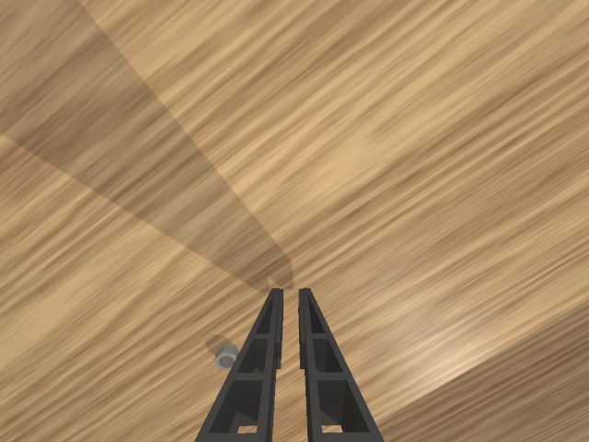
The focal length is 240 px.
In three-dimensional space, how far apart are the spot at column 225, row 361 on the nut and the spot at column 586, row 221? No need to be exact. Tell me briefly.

About 0.18 meters.

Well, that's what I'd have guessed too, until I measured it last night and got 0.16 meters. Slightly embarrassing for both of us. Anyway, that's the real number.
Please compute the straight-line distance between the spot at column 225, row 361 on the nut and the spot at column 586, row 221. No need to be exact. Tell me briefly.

Straight line: 0.16 meters.

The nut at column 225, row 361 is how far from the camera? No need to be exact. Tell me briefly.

Depth: 0.1 meters.

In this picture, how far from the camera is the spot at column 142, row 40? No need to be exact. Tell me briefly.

It's 0.07 meters away.

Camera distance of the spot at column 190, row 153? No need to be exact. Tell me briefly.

0.08 meters from the camera.

